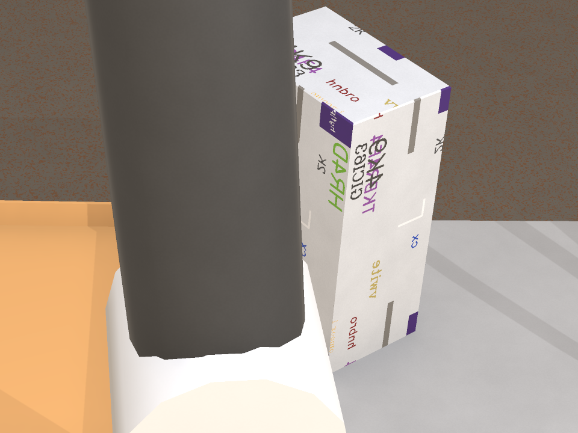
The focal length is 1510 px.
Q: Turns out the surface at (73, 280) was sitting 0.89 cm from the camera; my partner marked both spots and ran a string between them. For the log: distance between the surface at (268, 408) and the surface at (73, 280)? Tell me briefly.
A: Approximately 0.341 metres.
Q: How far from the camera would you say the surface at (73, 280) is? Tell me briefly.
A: That 0.89 cm doesn't fit this picture. I'd estimate 0.892 metres.
